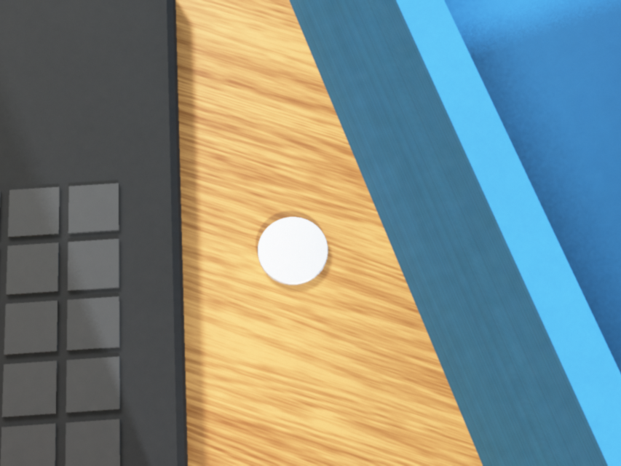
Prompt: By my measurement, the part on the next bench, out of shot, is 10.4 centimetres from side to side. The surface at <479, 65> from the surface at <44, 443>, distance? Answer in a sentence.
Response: The surface at <479, 65> and the surface at <44, 443> are 19 centimetres apart.

